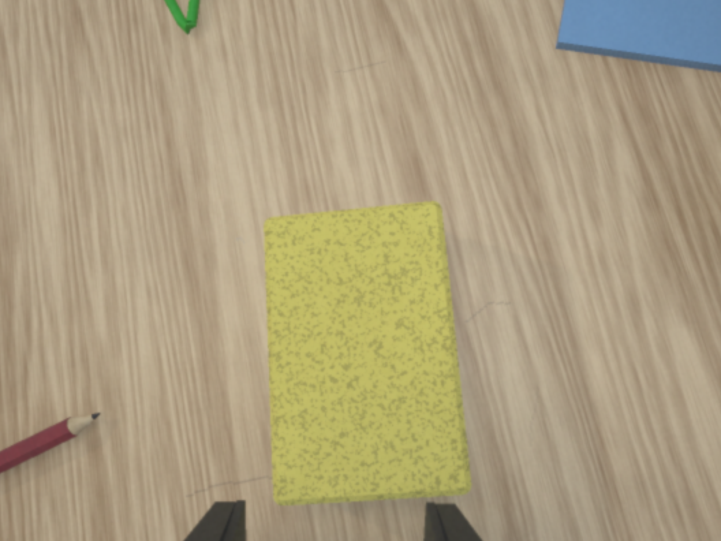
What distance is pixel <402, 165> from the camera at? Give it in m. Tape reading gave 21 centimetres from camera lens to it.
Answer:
0.21m
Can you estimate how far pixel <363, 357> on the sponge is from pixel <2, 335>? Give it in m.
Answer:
0.146m
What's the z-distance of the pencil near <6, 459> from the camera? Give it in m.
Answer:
0.191m
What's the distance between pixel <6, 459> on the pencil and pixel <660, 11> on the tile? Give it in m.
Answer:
0.293m
